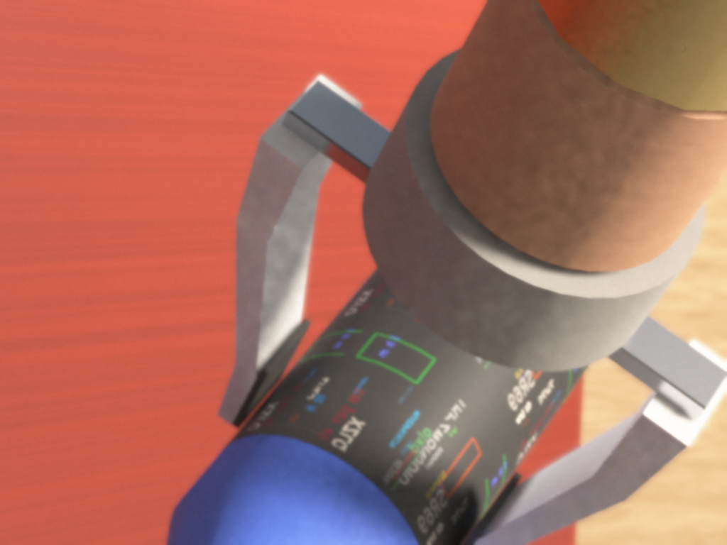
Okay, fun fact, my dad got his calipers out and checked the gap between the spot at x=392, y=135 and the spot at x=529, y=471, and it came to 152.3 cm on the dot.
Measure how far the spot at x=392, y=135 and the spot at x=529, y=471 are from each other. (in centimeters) 152.3 cm.
